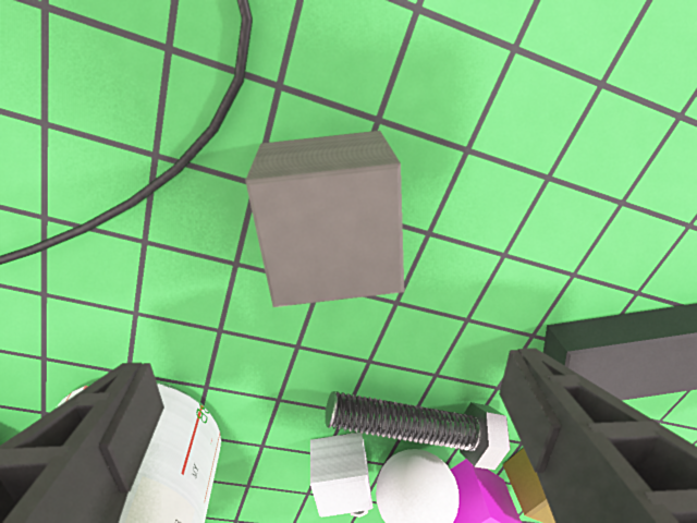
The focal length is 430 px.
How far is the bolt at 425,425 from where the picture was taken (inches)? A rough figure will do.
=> 7 inches.
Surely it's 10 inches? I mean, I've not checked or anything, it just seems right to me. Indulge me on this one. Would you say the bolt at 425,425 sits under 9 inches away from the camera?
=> Yep.
